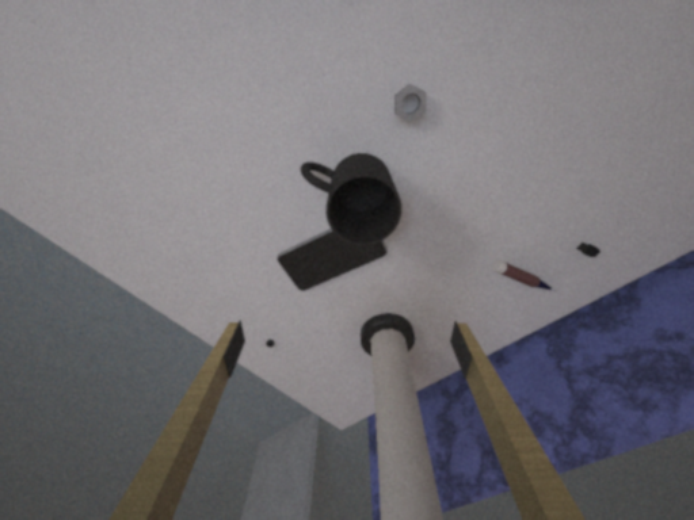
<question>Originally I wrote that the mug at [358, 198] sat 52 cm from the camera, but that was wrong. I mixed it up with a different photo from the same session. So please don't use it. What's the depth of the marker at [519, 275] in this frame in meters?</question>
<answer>~0.438 metres</answer>
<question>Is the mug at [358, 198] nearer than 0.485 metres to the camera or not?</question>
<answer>Yep</answer>
